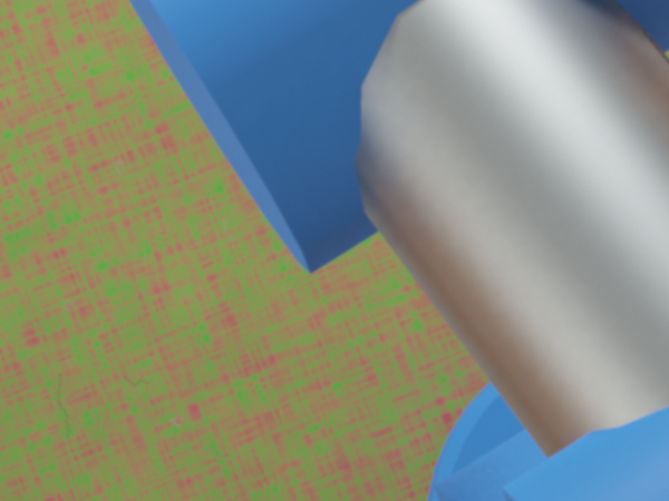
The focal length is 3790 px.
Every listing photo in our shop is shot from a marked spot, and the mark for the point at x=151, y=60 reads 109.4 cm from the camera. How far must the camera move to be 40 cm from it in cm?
69.4 cm
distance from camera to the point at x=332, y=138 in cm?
75 cm
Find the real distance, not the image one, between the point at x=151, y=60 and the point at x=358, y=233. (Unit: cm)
32.6 cm
